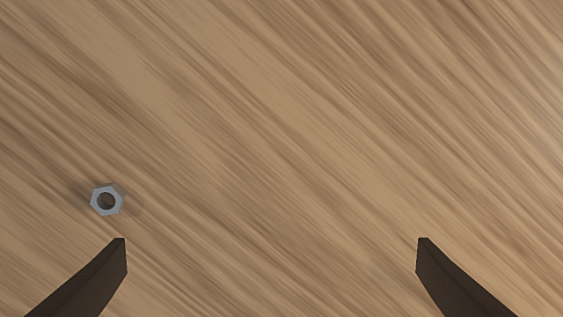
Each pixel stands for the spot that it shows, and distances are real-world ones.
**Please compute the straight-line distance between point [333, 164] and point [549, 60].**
13 cm

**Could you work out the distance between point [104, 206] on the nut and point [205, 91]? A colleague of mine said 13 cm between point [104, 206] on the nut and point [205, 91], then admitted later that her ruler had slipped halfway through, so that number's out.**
8.7 cm

